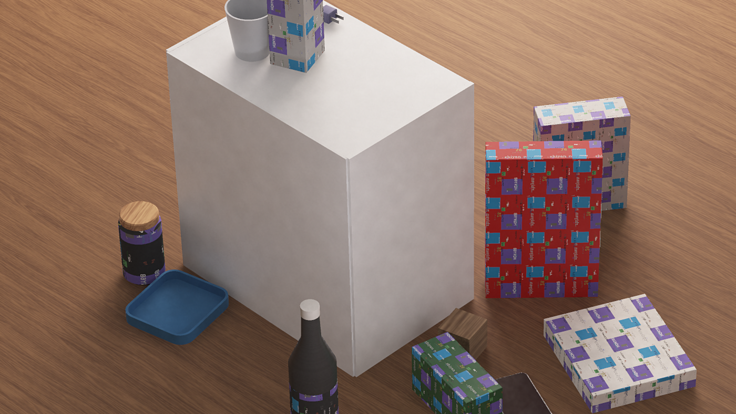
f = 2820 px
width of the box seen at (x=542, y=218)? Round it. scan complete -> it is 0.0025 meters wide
It looks closer to 0.2 meters, so I'd double-check that 0.0025 meters.
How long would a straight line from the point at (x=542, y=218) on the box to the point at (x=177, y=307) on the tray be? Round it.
0.6 meters
